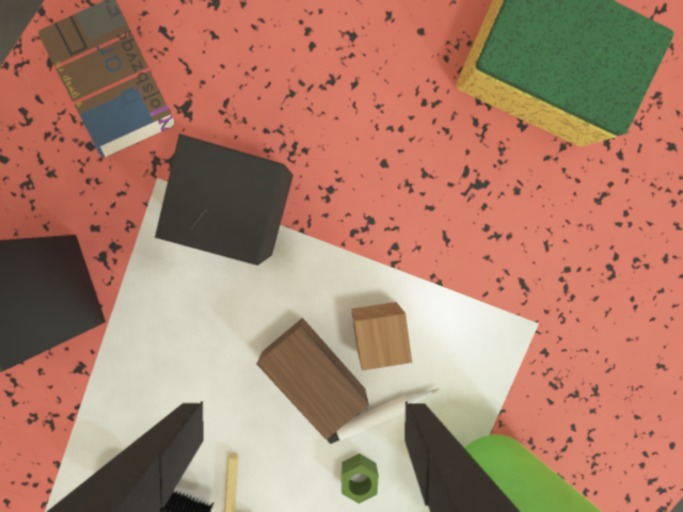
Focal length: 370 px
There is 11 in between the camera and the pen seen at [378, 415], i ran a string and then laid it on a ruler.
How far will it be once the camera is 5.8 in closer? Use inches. 5.2 in
